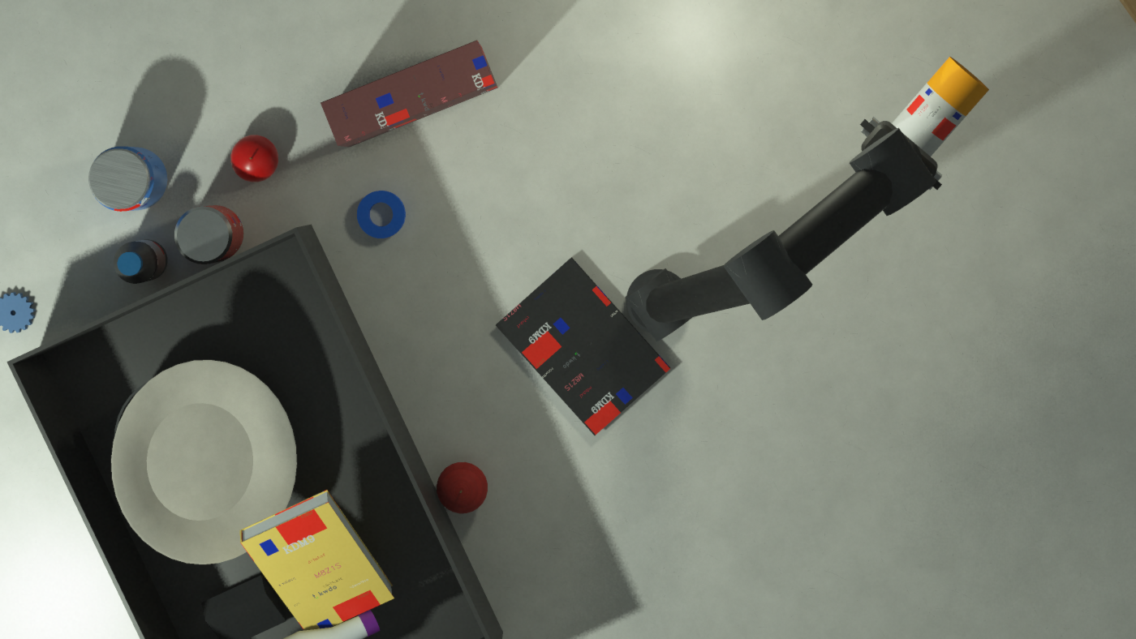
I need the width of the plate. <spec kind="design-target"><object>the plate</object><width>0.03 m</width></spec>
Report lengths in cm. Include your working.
Distance ≈ 285.6 cm
Edges: (133, 398), (265, 518)
Apparent size = sqrt((265 - 133)^2 + (518 - 398)^2) = 178 px
Focal length ≈ 2270 px
True size = distance * apparent size / focal length = 285.6 * 178 / 2270 = 22.4 cm
